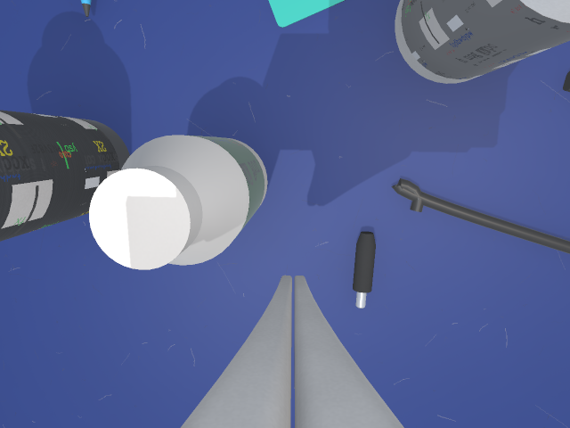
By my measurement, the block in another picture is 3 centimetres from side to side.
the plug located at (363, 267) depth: 22 centimetres
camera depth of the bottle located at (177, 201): 11 centimetres
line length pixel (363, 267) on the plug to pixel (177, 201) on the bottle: 13 centimetres
